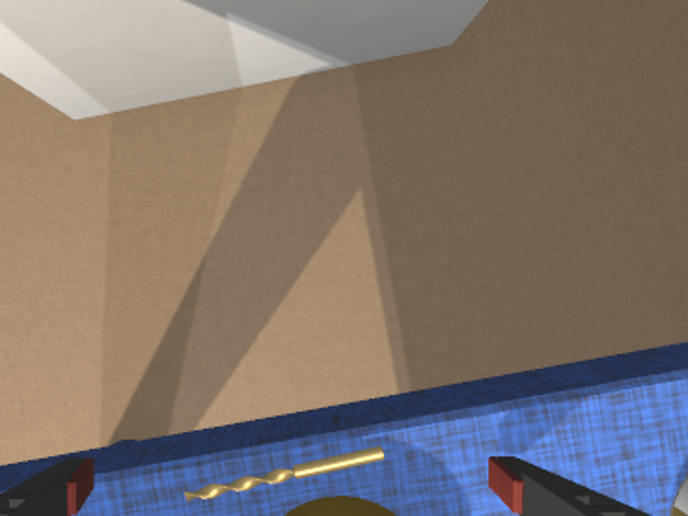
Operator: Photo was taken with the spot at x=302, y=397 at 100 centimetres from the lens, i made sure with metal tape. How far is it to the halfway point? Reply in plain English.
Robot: It works out to 50 centimetres.
